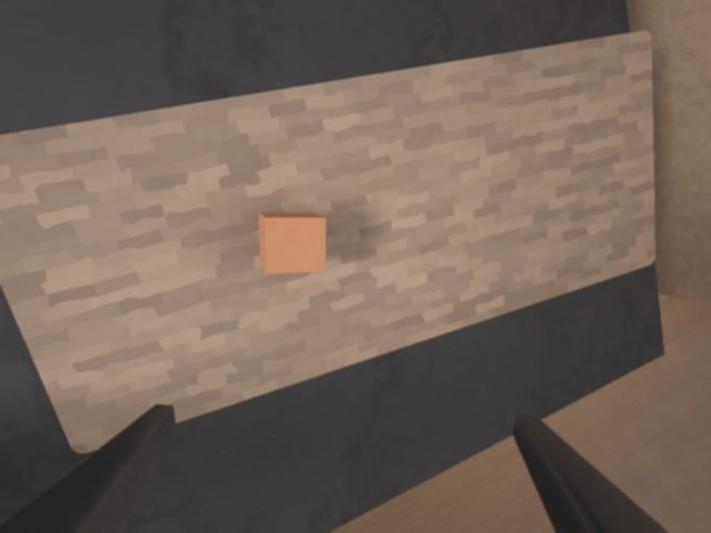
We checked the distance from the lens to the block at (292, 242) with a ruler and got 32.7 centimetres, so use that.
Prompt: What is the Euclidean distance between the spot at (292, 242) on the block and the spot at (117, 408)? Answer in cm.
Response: 20.7 centimetres.

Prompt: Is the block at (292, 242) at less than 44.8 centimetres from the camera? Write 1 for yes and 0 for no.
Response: 1

